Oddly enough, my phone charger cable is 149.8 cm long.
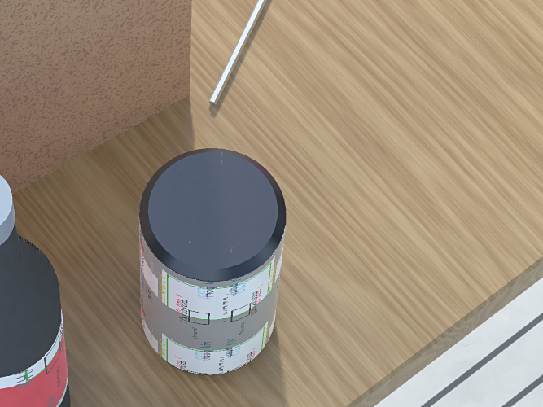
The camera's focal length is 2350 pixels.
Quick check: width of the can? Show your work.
Distance from the camera ≈ 106.7 cm
Endpoints: (140, 261), (281, 261)
Apparent span = 281 - 140 = 141 px
Real span = distance from the camera · apparent span / focal length = 106.7 · 141 / 2350 = 6.4 cm
